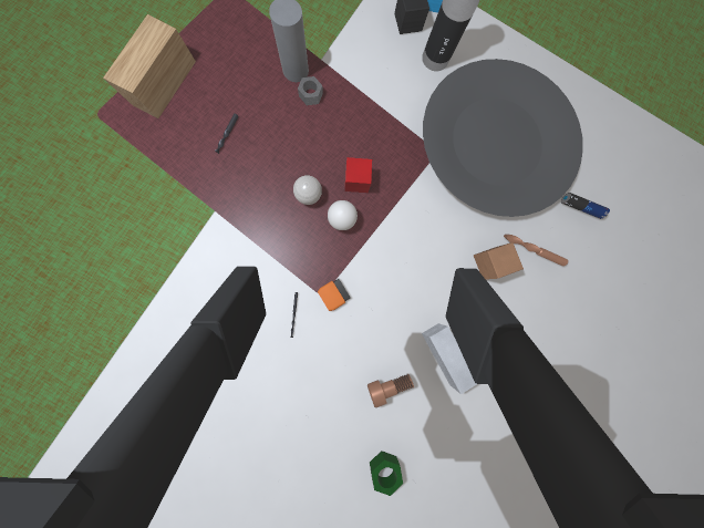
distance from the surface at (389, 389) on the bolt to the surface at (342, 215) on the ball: 23.8 centimeters
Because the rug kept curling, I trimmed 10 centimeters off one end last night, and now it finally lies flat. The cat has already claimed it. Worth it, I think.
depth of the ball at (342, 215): 35.1 centimeters
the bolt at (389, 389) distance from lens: 34.9 centimeters
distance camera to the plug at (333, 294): 37.1 centimeters
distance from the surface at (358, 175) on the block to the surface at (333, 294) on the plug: 16.9 centimeters
